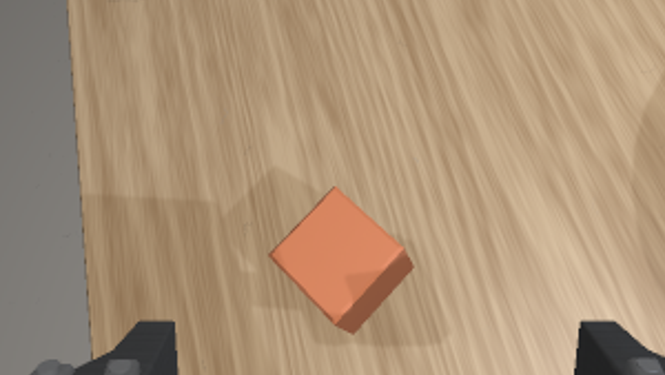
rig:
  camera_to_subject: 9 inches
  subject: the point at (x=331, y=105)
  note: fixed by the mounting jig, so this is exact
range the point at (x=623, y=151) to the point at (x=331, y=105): 4 inches.
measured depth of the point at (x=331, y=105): 9 inches.
